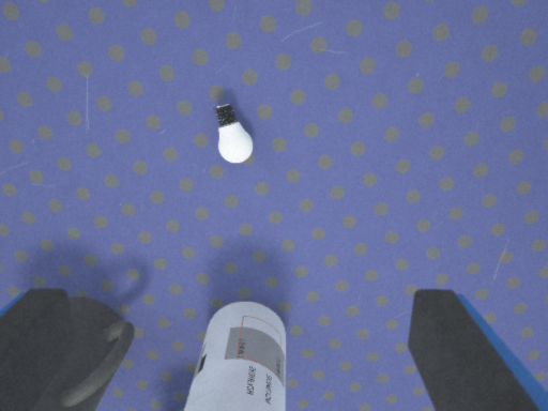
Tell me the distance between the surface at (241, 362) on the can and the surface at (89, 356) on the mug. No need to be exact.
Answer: My estimate is 0.12 metres.
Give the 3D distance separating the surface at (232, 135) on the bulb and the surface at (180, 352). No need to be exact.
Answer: About 0.2 metres, straight-line.
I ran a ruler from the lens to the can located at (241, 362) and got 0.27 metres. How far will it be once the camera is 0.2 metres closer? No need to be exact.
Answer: It works out to 0.07 metres.
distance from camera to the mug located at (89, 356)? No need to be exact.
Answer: It's 0.3 metres away.
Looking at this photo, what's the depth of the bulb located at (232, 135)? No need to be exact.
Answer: 0.28 metres from the camera.
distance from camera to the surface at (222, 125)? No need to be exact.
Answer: It's 0.28 metres away.
